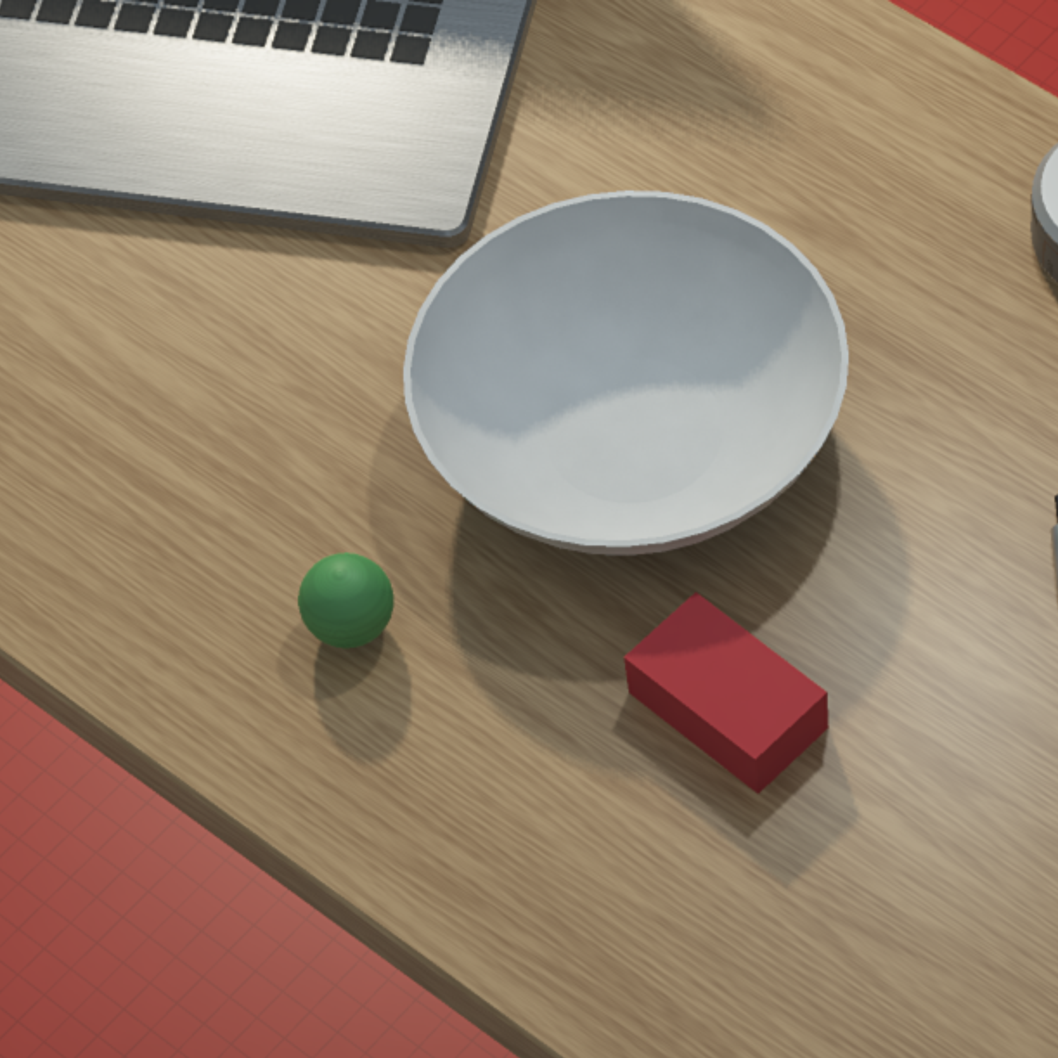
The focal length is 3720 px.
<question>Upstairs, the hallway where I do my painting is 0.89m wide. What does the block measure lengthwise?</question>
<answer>About 0.08m.</answer>
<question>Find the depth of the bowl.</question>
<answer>About 1.63m.</answer>
